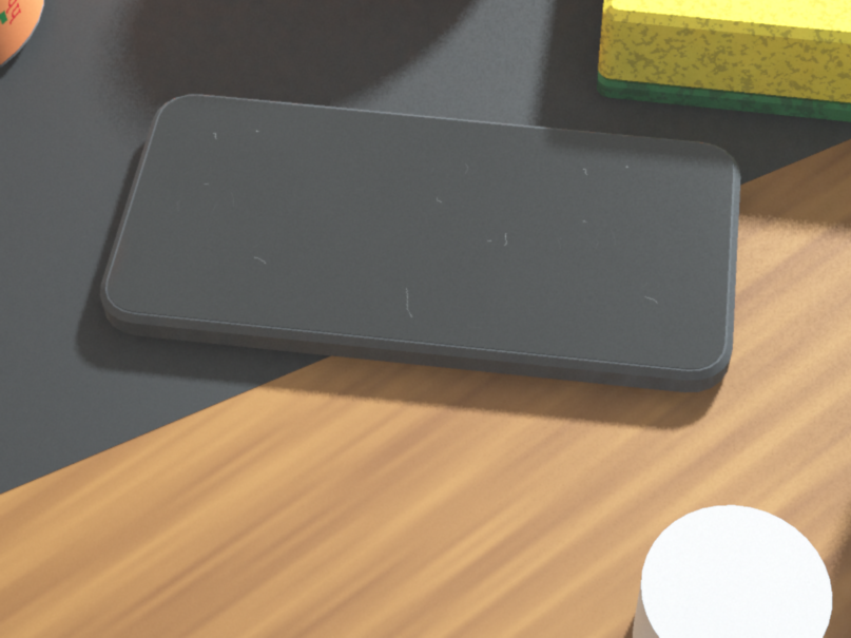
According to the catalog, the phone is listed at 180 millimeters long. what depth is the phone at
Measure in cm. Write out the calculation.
True span = 18.0 cm (given)
Edge pixels: (125, 210), (736, 271)
Apparent span = √((736 − 125)² + (271 − 210)²) = 614 px
Focal length ≈ 1700 px
Distance = focal length × true span ÷ apparent span = 1700 × 18.0 ÷ 614 = 49.8 cm
